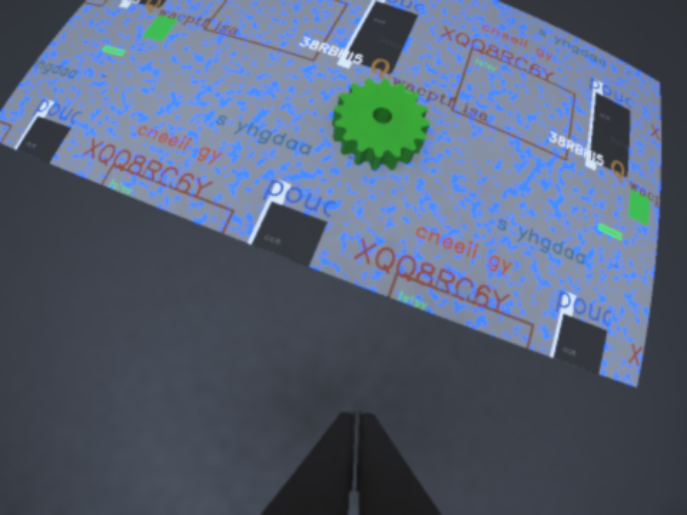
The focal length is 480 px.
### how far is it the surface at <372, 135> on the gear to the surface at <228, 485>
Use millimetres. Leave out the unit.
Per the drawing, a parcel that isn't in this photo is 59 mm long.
197

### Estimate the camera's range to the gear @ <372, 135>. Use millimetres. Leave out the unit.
253

